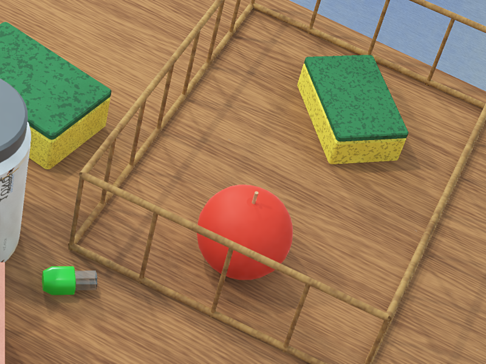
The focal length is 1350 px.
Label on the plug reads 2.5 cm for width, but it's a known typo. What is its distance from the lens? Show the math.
Actual span ~ 1.9 cm
Edges: (69, 266), (69, 294)
Span in pixels = 294 - 266 = 28 px
Depth = focal length * actual span / span in pixels = 1350 * 1.9 / 28 = 91.6 cm
